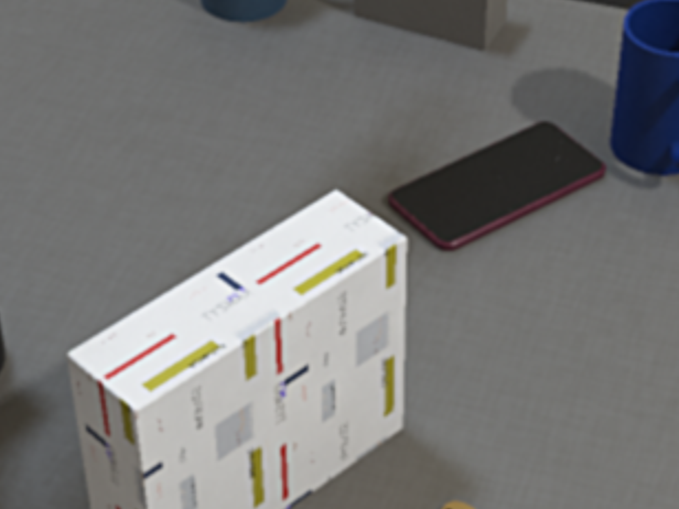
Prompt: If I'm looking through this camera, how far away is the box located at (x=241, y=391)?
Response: around 98.7 cm

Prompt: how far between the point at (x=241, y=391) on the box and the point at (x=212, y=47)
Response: around 49.9 cm

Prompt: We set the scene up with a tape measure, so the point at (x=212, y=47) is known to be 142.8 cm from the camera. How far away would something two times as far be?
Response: 285.6 cm

